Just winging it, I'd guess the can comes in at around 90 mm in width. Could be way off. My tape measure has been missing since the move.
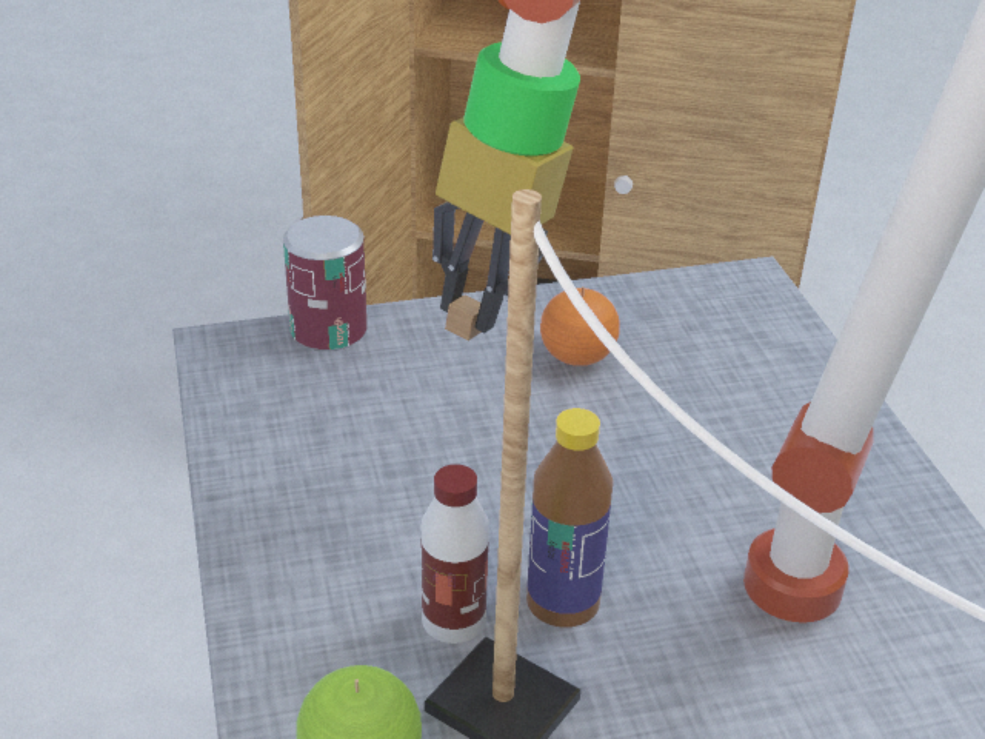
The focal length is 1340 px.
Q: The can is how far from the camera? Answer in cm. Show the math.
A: Physical size ≈ 7.2 cm
Endpoints: (286, 284), (365, 281)
Apparent size = √((365 − 286)² + (284 − 281)²) = 79 px
Depth = focal length × physical size ÷ apparent size = 1340 × 7.2 ÷ 79 = 122.1 cm
